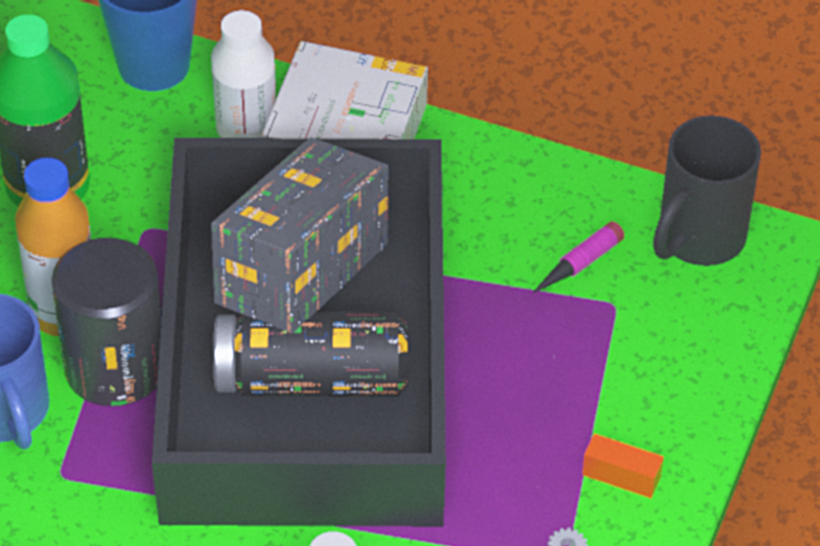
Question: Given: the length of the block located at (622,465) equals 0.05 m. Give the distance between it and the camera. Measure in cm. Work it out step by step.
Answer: Actual size = 5.0 cm (from the question)
Opposite edges: (584, 453), (660, 478)
Size in pixels = √((660 − 584)² + (478 − 453)²) = 80 px
Focal length ≈ 2790 px
Depth = focal length × actual size ÷ size in pixels = 2790 × 5.0 ÷ 80 = 174.4 cm
